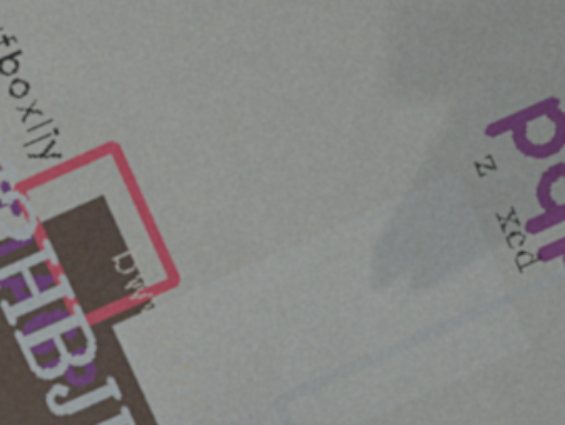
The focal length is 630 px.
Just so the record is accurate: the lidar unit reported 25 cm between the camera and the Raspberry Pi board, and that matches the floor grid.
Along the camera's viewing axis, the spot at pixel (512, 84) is 19.7 cm out.
